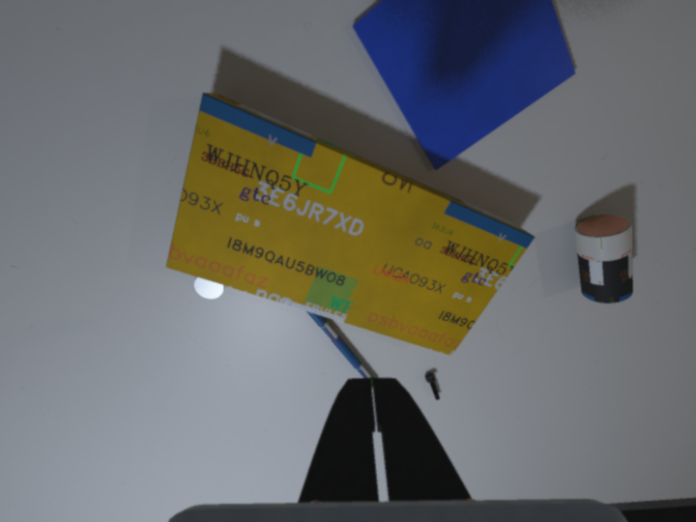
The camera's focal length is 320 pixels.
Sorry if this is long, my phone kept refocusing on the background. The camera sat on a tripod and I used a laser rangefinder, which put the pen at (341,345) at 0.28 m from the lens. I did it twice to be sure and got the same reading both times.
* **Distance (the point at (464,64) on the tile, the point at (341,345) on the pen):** 0.223 m
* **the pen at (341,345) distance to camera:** 0.28 m
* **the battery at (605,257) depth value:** 0.231 m
